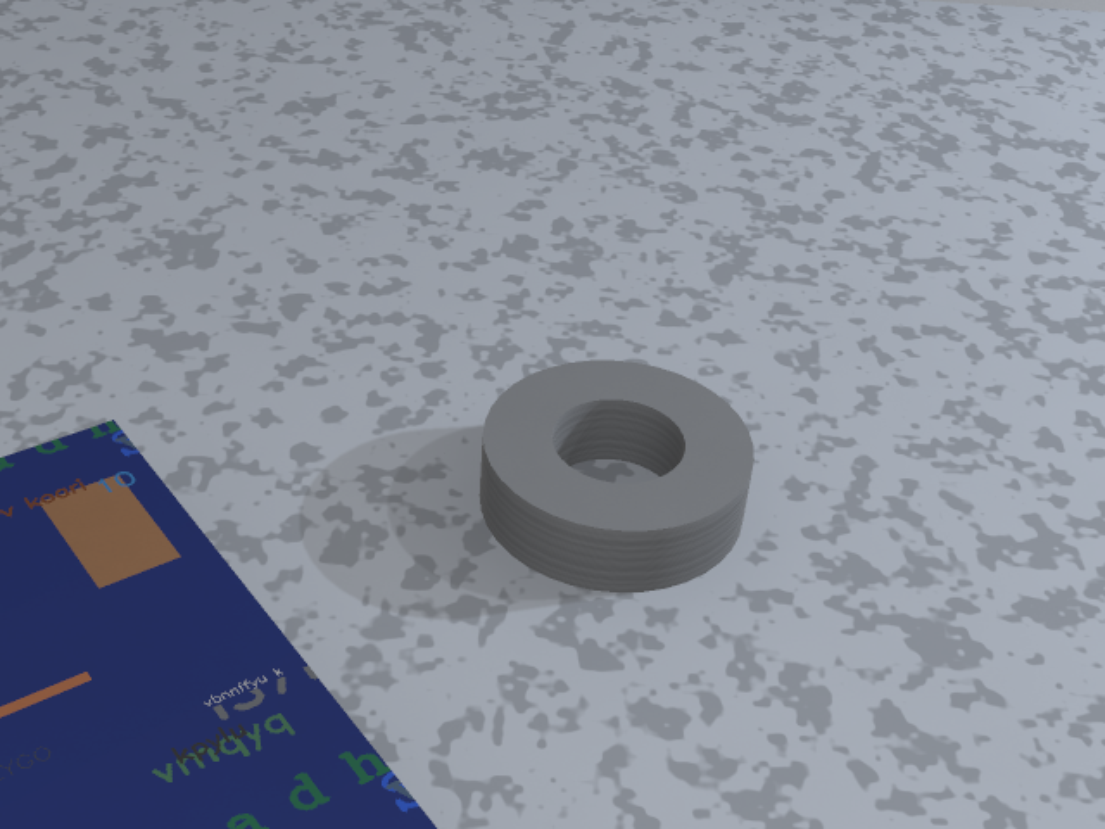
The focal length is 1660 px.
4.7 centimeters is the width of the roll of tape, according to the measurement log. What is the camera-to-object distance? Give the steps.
True span = 4.7 cm (your figure)
Opposite edges: (480, 476), (750, 476)
Span in the image = 750 - 480 = 270 px
Distance = focal length · true span / span in the image = 1660 · 4.7 / 270 = 28.9 cm
